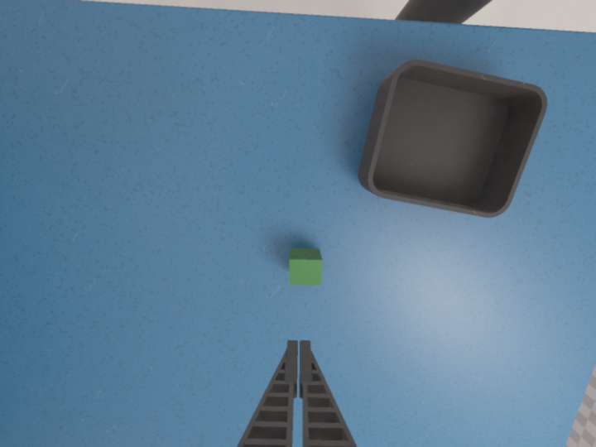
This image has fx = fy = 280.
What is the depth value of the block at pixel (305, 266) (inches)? 9.8 inches.
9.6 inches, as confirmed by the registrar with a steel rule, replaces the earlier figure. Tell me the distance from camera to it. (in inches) 9.6 inches.
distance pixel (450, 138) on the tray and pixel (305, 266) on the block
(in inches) 6.6 inches.
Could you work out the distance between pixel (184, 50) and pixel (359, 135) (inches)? 6.3 inches.
